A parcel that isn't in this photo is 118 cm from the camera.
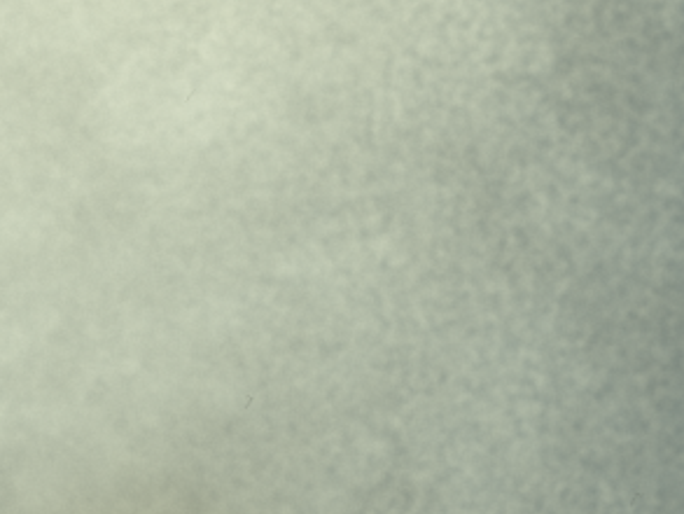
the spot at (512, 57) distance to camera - 47.6 cm.
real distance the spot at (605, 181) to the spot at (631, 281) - 3.9 cm.
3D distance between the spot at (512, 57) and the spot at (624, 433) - 14.7 cm.
